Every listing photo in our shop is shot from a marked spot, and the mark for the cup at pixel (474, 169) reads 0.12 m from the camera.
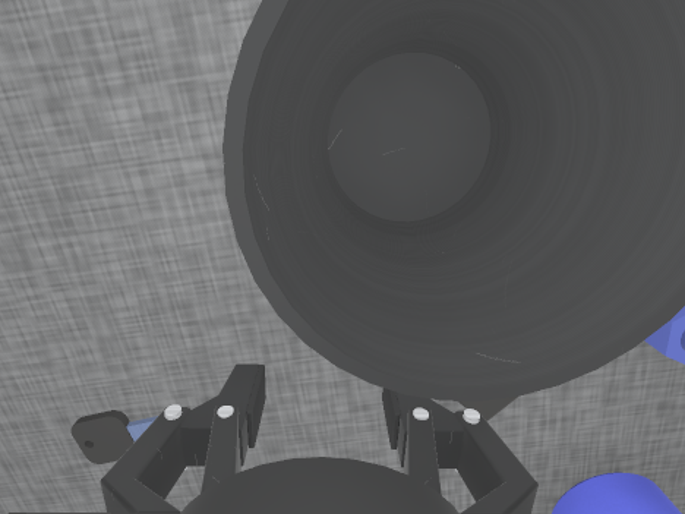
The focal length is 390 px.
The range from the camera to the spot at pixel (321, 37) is 0.065 m.
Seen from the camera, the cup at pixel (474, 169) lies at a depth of 0.12 m.
